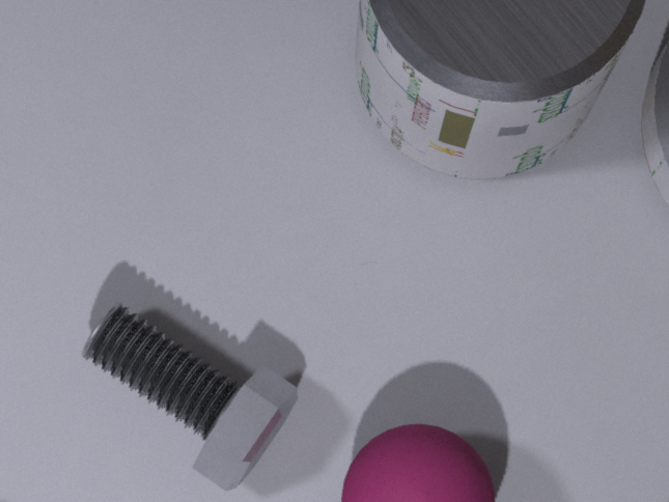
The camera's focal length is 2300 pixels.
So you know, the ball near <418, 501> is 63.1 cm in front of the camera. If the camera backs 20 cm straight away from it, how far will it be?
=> 83.1 cm
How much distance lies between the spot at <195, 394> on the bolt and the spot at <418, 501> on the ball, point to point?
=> 7.3 cm
